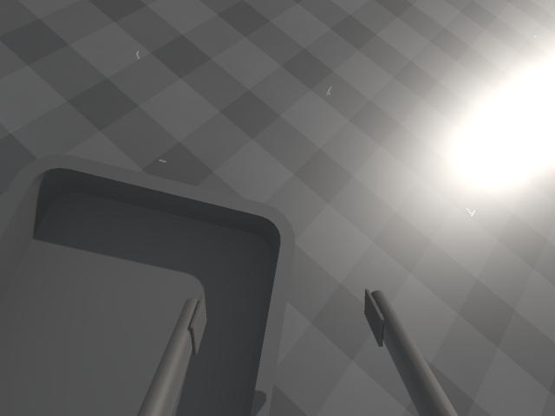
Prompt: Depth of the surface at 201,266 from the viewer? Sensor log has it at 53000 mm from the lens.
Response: 53000 mm can't be right. It looks like about 174 mm.

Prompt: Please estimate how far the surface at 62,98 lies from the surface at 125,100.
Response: 32 mm

